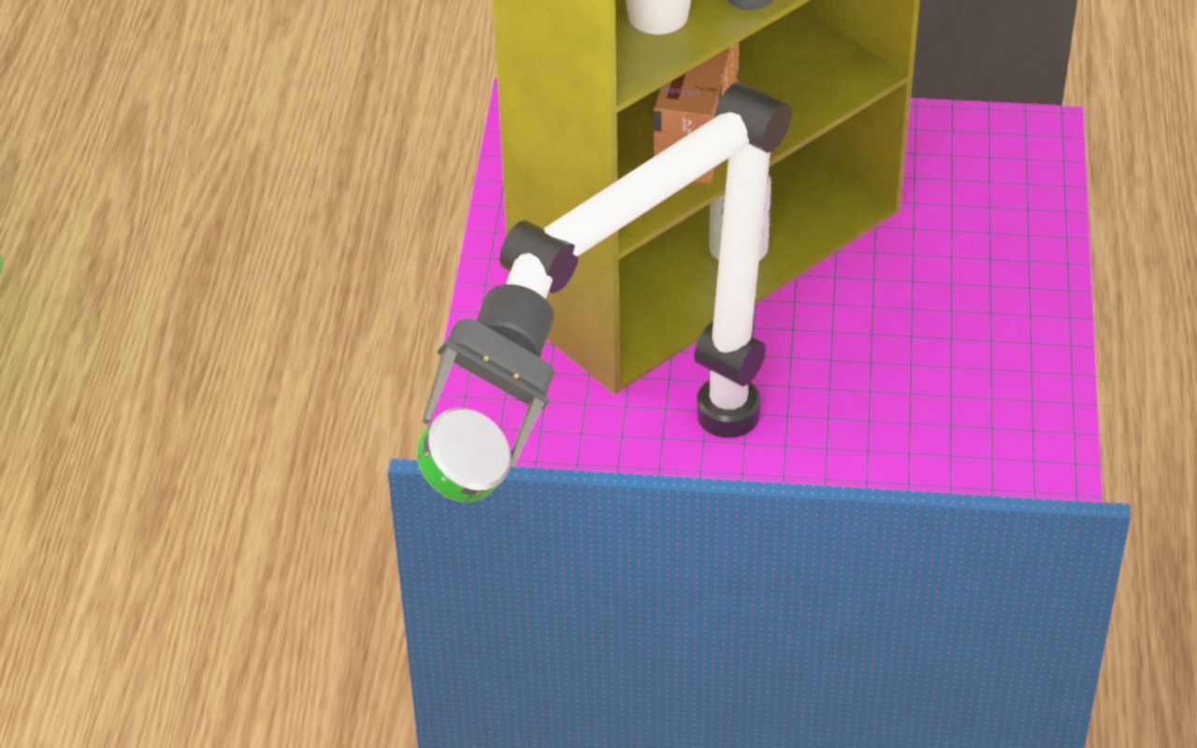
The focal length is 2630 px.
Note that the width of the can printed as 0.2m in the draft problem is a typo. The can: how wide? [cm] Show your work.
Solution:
Distance from the camera ≈ 243.0 cm
Opposite edges: (431, 423), (495, 486)
Size in pixels = √((495 − 431)² + (486 − 423)²) = 90 px
Actual size = distance from the camera × size in pixels / focal length = 243.0 × 90 / 2630 = 8.3 cm
